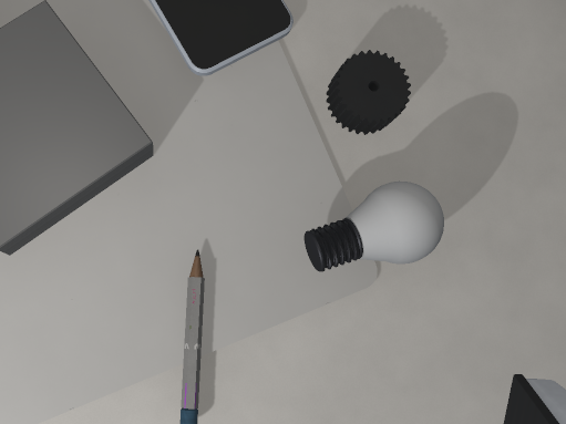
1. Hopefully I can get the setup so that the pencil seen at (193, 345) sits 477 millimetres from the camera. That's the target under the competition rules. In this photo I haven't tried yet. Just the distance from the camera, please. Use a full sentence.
The distance between the lens and the pencil seen at (193, 345) is 352 millimetres.
